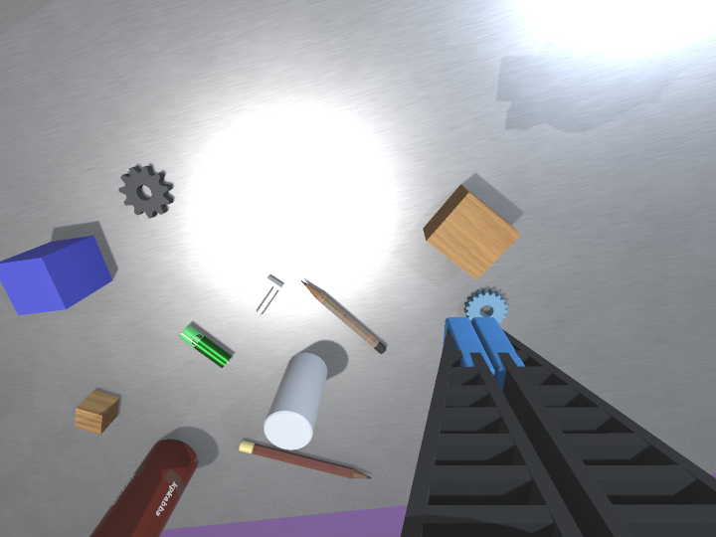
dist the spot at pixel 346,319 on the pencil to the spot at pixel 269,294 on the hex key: 2.8 in.
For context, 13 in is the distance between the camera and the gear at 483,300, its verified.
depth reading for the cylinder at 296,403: 12.2 in.
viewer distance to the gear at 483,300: 13 in.
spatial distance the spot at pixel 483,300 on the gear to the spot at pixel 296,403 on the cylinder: 6.8 in.
